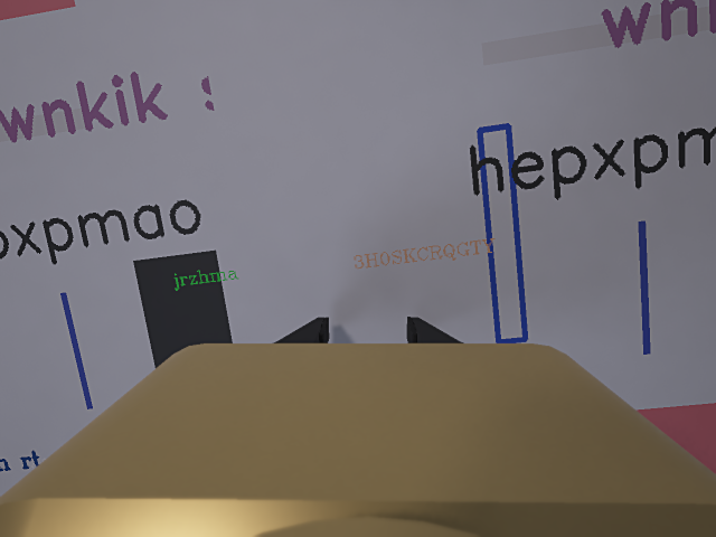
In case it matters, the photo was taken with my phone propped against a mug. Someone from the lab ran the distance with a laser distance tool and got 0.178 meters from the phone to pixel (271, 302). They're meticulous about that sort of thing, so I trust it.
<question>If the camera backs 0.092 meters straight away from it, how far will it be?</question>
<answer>0.27 meters.</answer>
